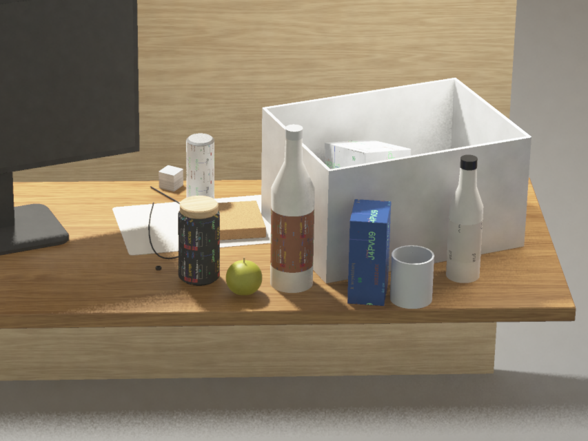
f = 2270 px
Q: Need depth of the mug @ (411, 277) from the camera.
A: Its depth is about 3.93 m.
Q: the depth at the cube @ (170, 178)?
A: About 4.36 m from the camera.
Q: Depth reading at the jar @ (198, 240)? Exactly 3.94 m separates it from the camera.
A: 3.94 m from the camera.
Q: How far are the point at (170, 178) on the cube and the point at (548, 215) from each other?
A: It comes to 1.66 m.
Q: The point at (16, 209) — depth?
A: The depth is 4.23 m.
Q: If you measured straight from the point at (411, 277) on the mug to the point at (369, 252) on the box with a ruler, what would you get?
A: It comes to 0.09 m.
